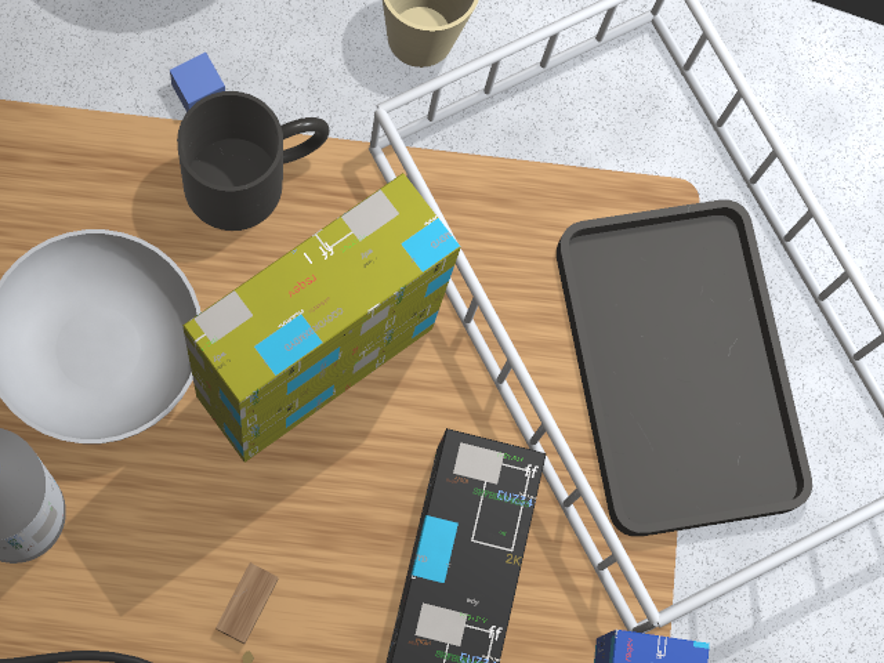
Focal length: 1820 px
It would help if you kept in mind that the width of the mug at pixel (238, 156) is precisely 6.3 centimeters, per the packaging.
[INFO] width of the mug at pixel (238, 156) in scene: 6.3 centimeters.
